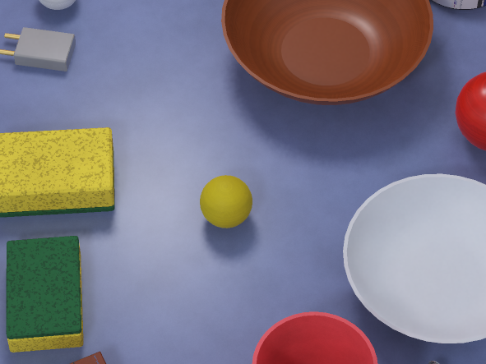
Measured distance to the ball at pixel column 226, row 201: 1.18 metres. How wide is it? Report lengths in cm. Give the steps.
Distance from the camera ~ 118.0 cm (from the question)
Endpoints: (200, 201), (252, 201)
Size in pixels = 252 - 200 = 52 px
Focal length ~ 1690 px
Actual size = distance from the camera * size in pixels / focal length = 118.0 * 52 / 1690 = 3.6 cm
